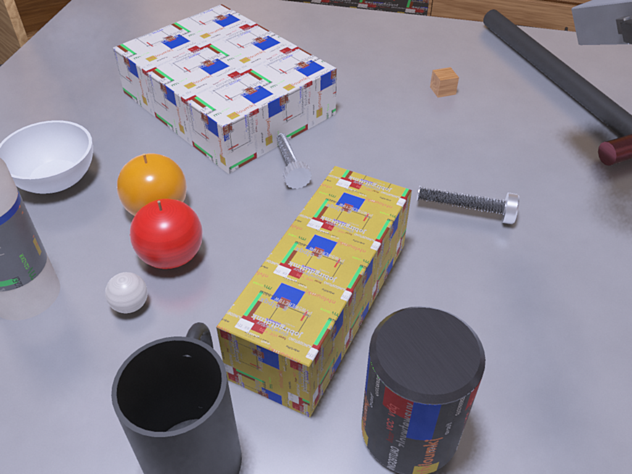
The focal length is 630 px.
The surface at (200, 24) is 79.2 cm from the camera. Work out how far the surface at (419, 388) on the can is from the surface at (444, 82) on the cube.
49.2 cm.
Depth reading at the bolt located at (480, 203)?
62.9 cm.
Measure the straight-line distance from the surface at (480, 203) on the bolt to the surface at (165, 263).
31 cm.
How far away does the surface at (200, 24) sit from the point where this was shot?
79.2 cm.
